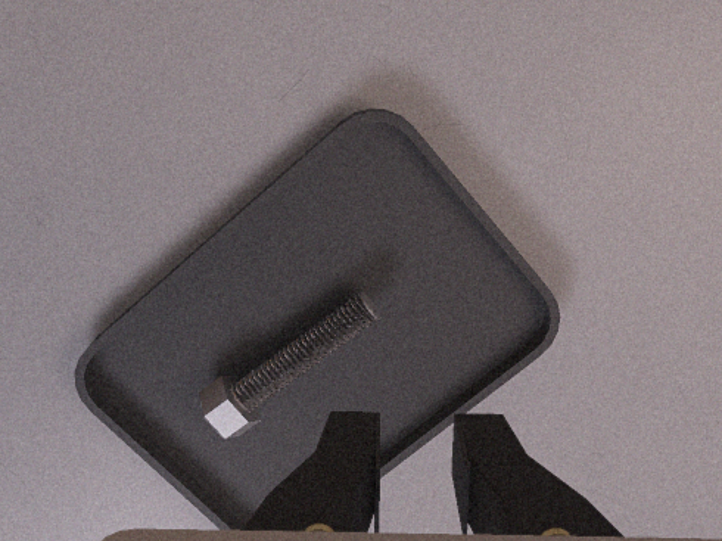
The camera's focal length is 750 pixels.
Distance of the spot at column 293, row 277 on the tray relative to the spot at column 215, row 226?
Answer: about 0.032 metres
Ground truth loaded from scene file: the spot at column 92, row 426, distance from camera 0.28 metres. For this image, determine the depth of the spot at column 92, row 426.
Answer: 0.28 metres
